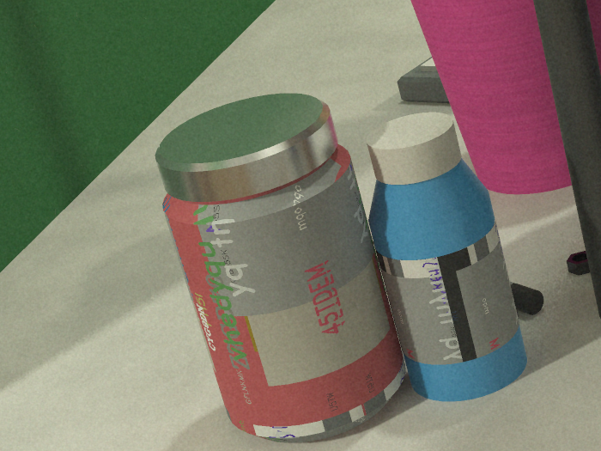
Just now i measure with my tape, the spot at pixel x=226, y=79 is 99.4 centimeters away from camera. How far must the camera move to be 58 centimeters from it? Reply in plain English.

That would be 41.4 centimeters.

